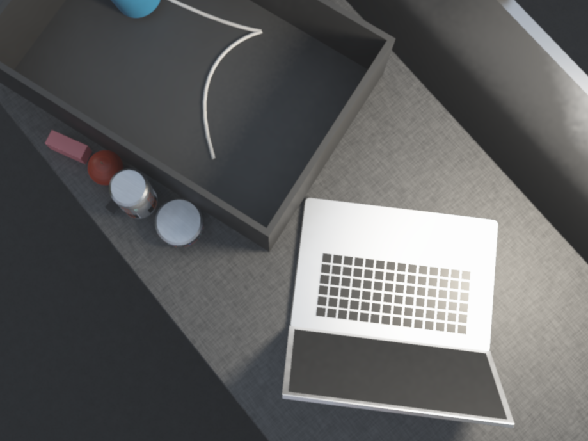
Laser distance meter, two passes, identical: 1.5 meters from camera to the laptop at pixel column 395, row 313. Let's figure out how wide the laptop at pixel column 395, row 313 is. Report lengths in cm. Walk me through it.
Distance from the camera = 150.0 cm (as stated)
Edges: (293, 298), (491, 322)
Size in pixels = √((491 - 293)² + (322 - 298)²) = 199 px
Focal length ≈ 860 px
Real size = distance from the camera · size in pixels / focal length = 150.0 · 199 / 860 = 34.7 cm
